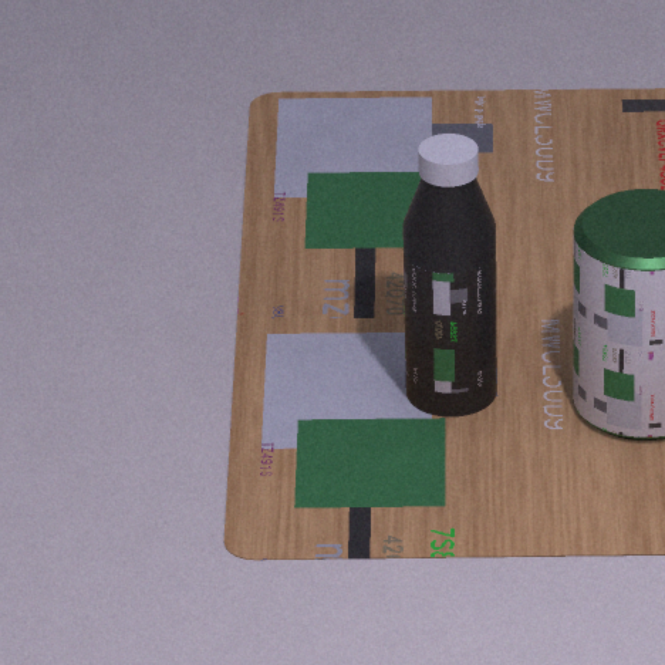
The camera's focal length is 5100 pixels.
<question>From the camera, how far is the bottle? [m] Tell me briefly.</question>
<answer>Its depth is about 2.57 meters.</answer>
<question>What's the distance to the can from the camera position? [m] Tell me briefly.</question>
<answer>2.55 meters or so.</answer>
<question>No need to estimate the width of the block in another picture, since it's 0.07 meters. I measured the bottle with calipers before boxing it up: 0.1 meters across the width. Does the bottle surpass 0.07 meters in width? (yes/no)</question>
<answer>Yes.</answer>
